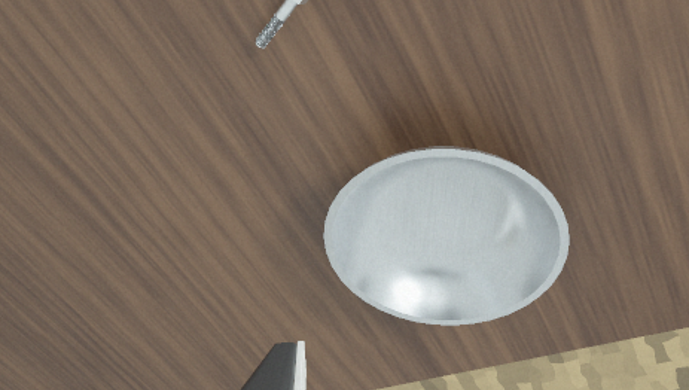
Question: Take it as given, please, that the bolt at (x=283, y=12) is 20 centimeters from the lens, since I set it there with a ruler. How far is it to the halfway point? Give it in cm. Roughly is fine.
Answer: That would be 10 centimeters.

